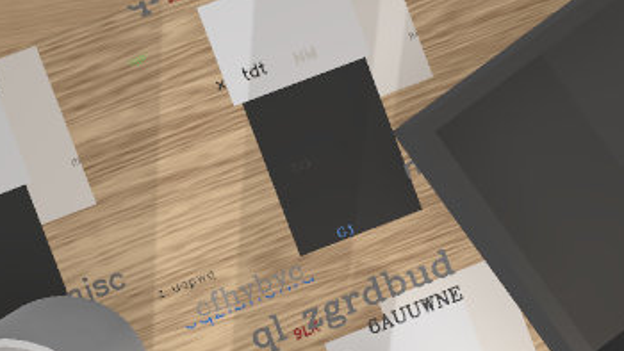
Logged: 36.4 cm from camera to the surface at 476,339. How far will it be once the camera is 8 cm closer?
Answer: 28.4 cm
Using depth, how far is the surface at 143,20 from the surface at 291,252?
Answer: 13.6 cm
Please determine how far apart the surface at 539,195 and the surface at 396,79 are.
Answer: 9.2 cm
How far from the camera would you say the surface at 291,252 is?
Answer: 35.6 cm
